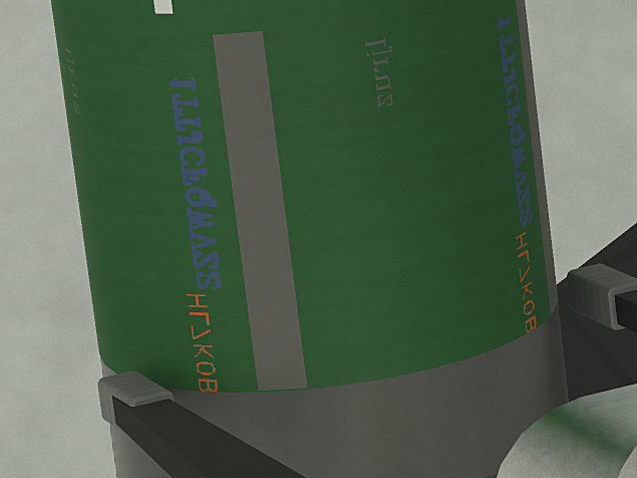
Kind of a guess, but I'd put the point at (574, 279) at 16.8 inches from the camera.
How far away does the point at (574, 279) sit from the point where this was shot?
33.7 inches

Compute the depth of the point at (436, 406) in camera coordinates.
32.2 inches

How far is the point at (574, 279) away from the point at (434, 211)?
2.1 inches

